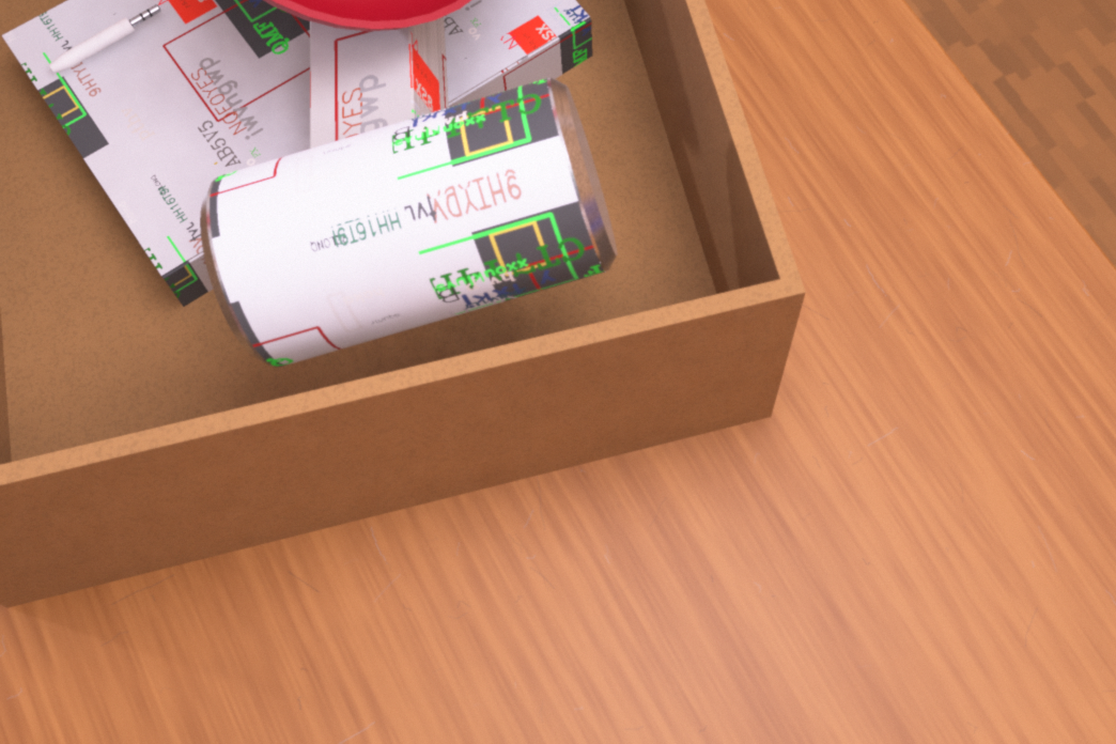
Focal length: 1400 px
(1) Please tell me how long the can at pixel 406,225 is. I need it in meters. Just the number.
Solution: 0.123
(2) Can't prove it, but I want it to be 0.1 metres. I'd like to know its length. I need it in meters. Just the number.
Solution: 0.123
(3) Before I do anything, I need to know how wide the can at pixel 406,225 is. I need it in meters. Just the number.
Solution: 0.064
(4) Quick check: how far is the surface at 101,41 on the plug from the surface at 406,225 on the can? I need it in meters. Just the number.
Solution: 0.24
